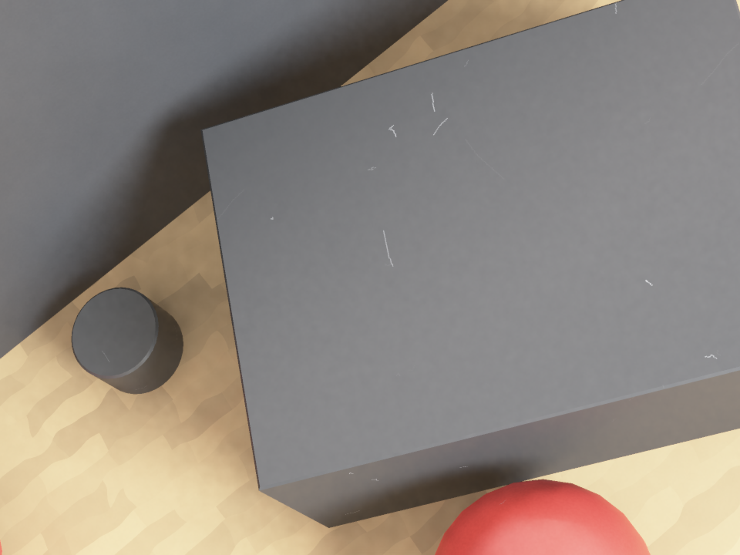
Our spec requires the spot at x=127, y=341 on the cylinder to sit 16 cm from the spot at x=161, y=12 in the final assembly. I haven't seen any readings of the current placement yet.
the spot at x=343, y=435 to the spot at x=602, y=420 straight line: 7.5 cm
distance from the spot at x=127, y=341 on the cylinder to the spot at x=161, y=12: 12 cm
